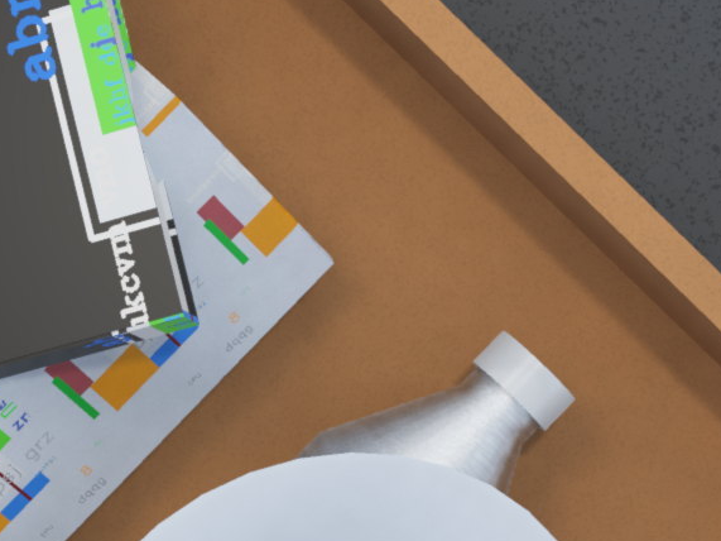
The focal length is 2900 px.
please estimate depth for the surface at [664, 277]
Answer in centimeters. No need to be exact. 84
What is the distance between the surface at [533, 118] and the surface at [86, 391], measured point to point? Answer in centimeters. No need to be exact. 15
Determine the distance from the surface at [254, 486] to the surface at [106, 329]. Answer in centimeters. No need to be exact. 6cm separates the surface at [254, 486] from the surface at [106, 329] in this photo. 6
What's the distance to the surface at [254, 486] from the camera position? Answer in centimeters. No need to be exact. 80
